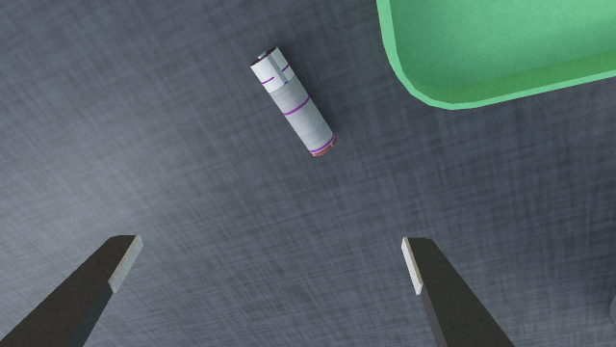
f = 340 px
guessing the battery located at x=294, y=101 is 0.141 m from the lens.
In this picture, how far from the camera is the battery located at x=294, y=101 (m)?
approx. 0.19 m
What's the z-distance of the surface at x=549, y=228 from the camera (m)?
approx. 0.247 m
